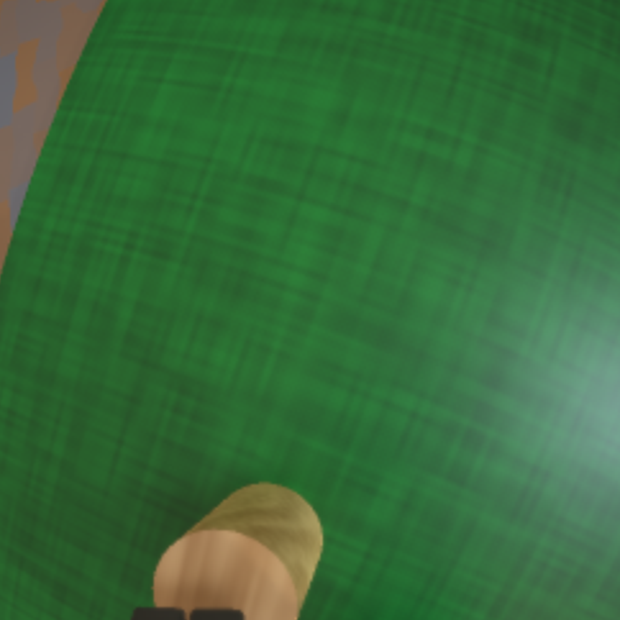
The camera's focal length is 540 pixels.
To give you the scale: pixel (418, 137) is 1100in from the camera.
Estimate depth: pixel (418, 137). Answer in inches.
1100in can't be right. It looks like about 5.8in.
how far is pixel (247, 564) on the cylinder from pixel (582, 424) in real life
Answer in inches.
3.8in
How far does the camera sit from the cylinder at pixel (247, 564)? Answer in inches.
3.9in
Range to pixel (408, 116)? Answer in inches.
5.9in
